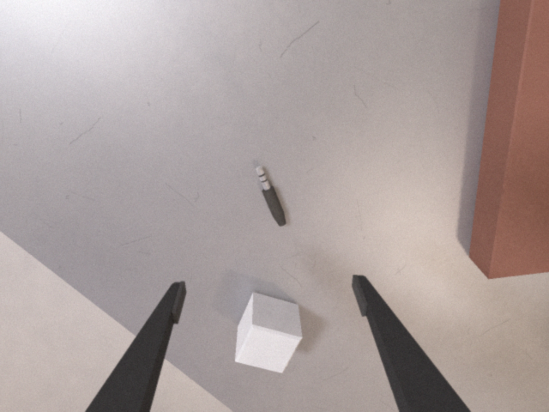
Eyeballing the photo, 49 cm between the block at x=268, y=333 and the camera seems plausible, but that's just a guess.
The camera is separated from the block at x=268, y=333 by 21.9 cm.
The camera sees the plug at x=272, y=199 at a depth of 20.8 cm.
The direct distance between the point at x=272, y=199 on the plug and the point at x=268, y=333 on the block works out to 7.9 cm.
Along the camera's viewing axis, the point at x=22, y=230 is 22 cm out.
